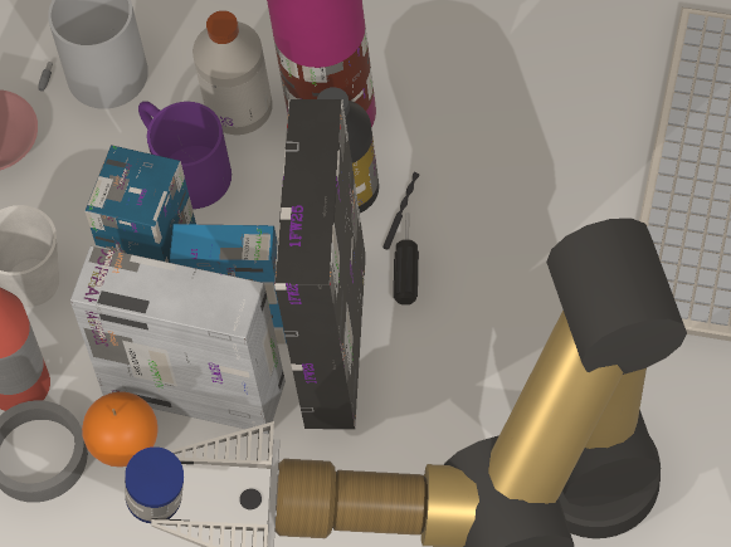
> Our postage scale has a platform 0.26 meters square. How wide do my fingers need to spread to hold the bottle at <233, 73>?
0.06 meters
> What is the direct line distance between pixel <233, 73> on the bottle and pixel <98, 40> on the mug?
0.21 meters
